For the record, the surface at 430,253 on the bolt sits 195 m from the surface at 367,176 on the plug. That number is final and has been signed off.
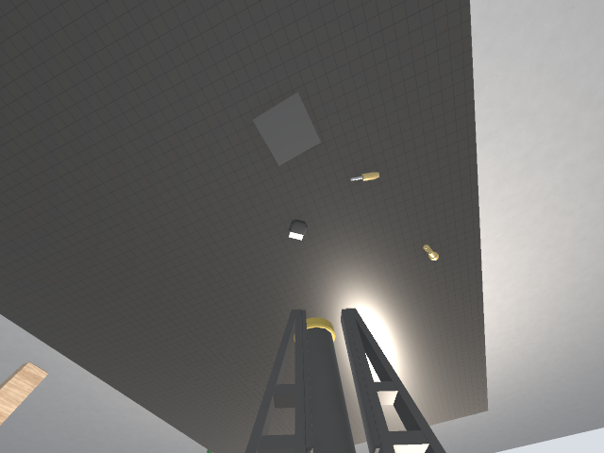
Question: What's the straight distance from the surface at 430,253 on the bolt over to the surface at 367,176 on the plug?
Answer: Roughly 195 mm. The 195 m figure must have the wrong number or unit.

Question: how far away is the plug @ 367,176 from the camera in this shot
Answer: About 330 mm from the camera.

